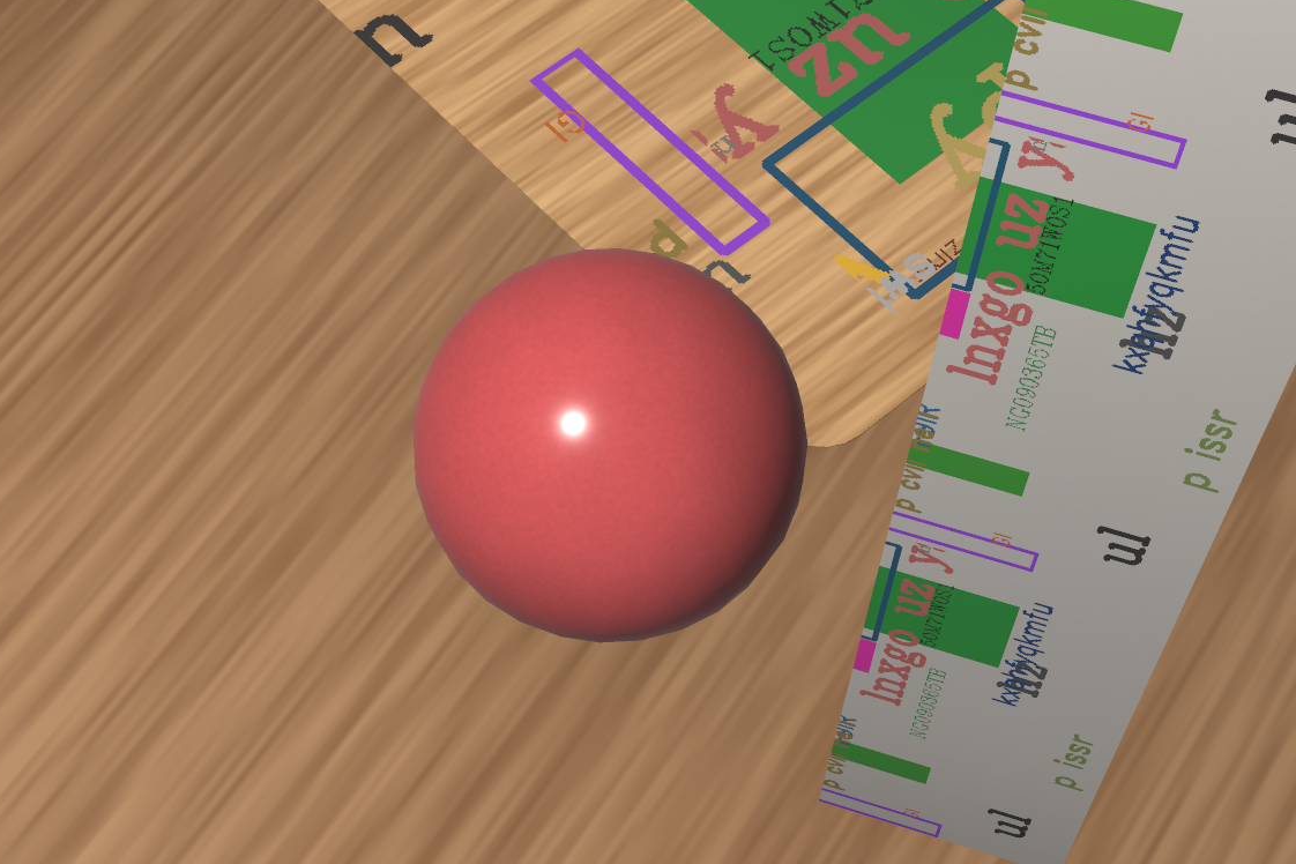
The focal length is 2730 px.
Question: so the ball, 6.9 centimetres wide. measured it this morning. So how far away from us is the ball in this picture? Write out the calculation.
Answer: True size = 6.9 cm (your figure)
Edge pixels: (414, 445), (806, 445)
Size in pixels = 806 - 414 = 392 px
Distance from the camera = focal length * true size / size in pixels = 2730 * 6.9 / 392 = 48.1 cm
